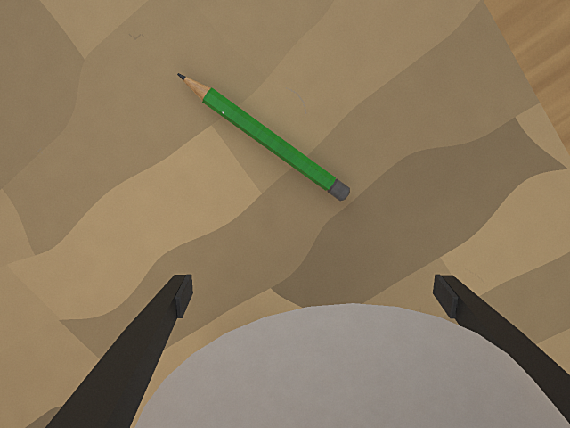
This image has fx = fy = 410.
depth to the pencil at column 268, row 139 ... 17.5 centimeters
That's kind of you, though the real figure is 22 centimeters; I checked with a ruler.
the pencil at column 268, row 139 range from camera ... 22 centimeters
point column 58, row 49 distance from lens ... 21.7 centimeters
